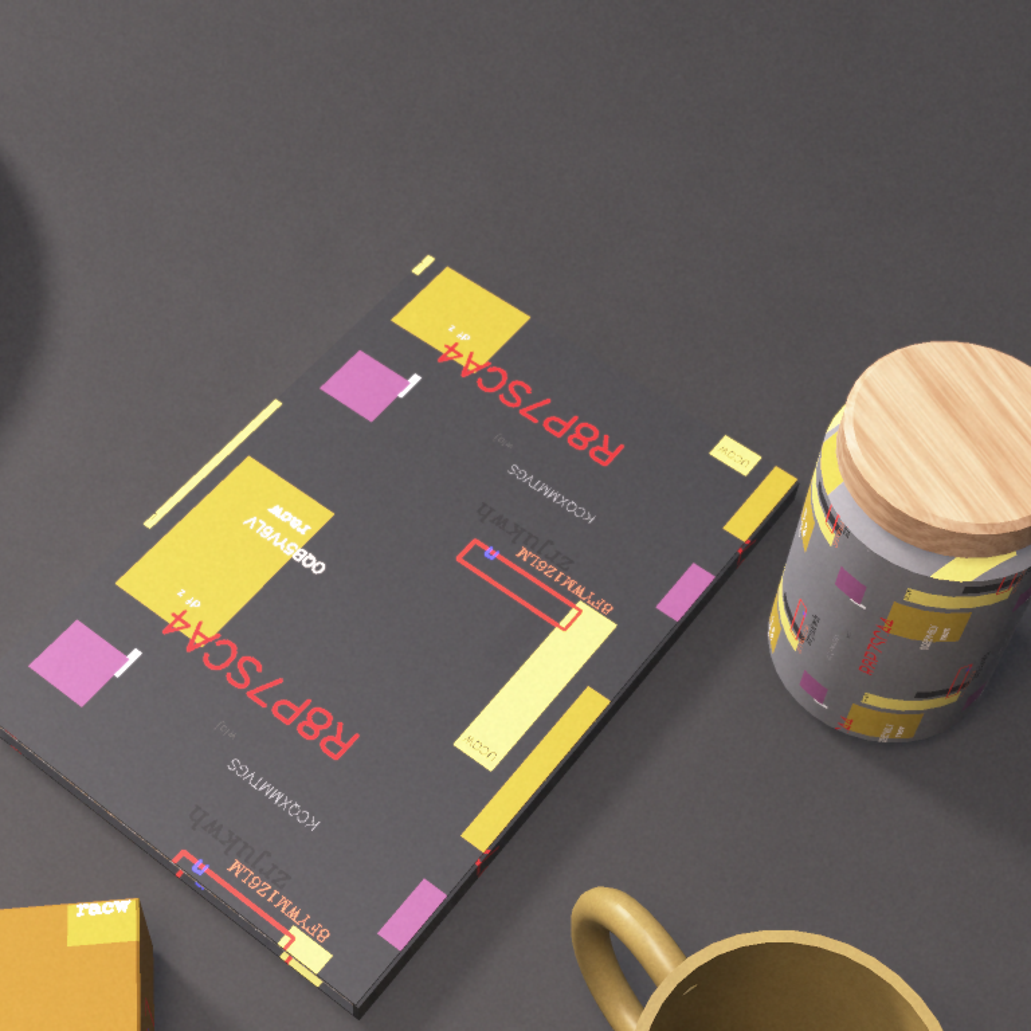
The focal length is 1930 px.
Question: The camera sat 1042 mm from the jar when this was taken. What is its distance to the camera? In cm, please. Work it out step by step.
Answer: Distance = 104.2 cm (as stated)
There's nothing to calculate: the depth is 104.2 cm.
